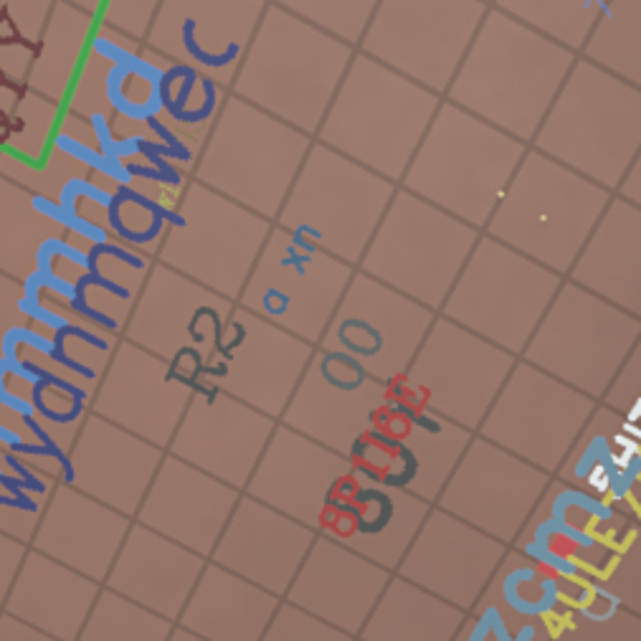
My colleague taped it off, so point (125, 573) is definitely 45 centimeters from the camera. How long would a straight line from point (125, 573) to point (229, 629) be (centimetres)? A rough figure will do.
About 4 centimeters
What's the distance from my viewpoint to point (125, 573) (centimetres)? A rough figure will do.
45 centimeters
